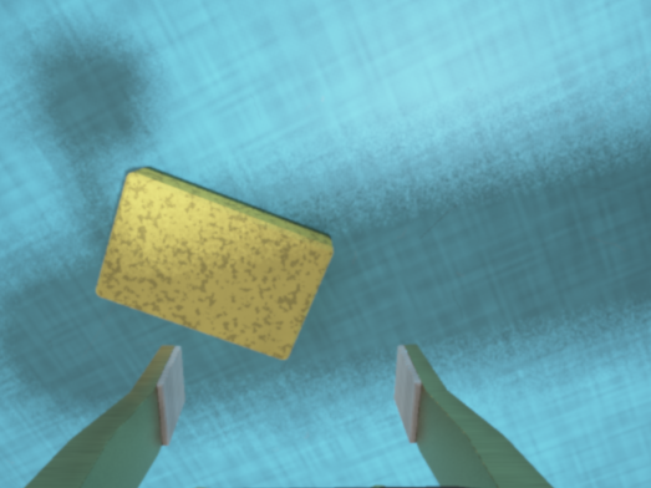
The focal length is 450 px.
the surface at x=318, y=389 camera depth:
279 millimetres
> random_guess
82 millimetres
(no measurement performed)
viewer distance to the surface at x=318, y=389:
279 millimetres
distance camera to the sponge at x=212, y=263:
225 millimetres
